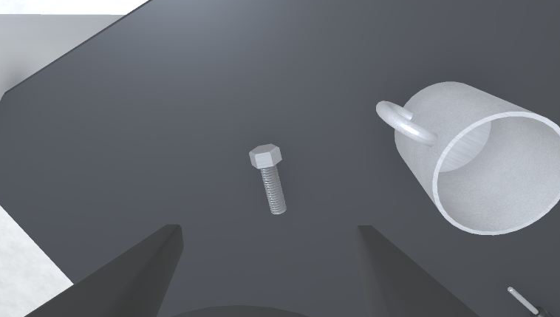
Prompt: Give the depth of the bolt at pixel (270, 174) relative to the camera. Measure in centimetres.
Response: Around 32.9 cm.

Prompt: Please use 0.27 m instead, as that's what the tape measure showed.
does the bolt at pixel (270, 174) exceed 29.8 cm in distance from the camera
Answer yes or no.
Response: No

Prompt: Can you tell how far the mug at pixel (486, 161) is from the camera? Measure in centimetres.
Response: The camera is 25.4 cm from the mug at pixel (486, 161).

